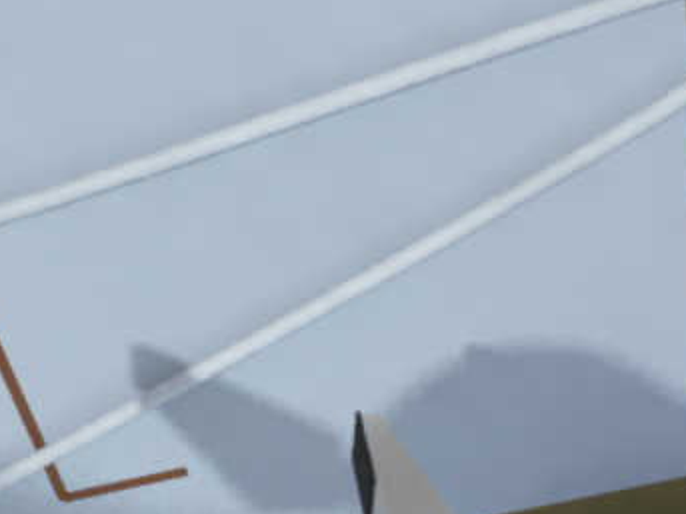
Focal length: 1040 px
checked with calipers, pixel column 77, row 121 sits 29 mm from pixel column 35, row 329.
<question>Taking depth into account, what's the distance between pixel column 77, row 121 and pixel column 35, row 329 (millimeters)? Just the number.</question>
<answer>29</answer>
